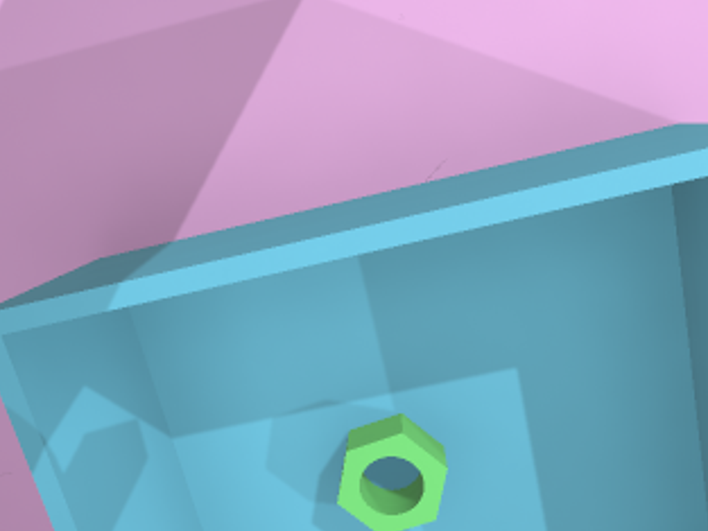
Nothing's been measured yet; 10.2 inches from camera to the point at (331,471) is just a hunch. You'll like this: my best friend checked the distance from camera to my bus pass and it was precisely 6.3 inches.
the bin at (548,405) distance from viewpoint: 9.2 inches
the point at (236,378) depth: 9.4 inches
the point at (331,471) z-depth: 9.6 inches
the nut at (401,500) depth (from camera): 9.2 inches
